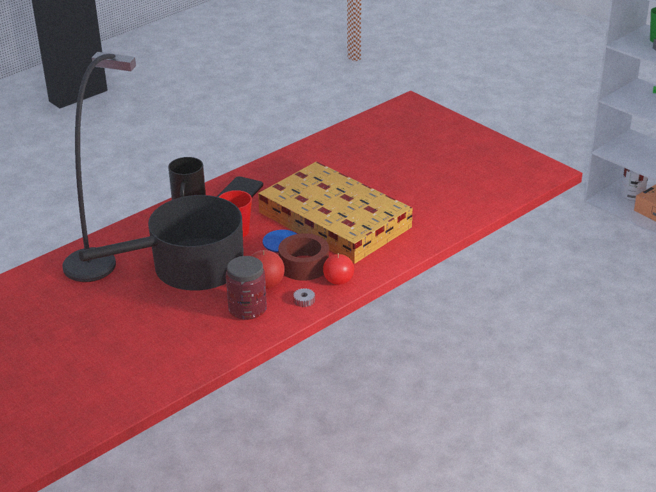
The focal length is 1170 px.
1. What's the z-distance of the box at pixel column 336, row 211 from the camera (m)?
2.63 metres
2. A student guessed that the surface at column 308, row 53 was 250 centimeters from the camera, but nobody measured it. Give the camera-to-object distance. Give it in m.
5.4 metres
